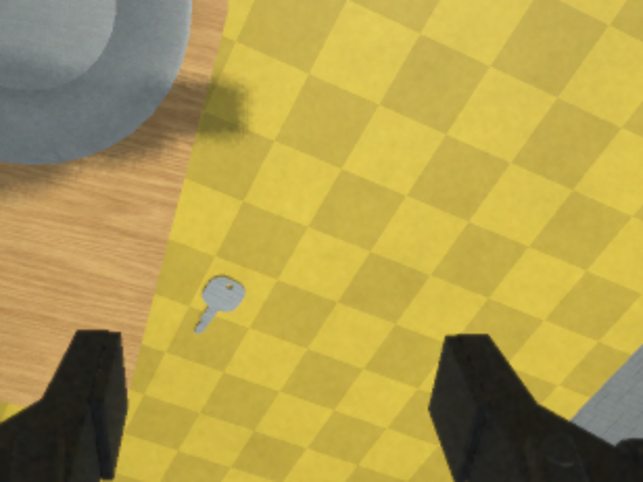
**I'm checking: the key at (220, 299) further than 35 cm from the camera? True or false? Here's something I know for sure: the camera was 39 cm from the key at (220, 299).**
true

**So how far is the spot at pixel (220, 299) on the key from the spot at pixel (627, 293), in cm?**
27 cm

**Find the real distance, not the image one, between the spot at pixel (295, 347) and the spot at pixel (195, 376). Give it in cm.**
8 cm

